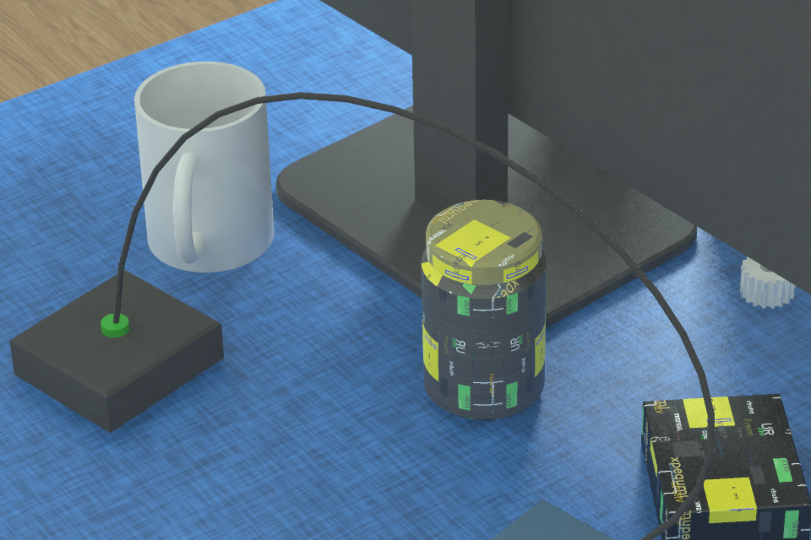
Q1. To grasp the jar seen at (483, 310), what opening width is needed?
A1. 0.06 meters

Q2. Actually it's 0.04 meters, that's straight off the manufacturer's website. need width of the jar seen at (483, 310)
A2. 0.04 meters wide.

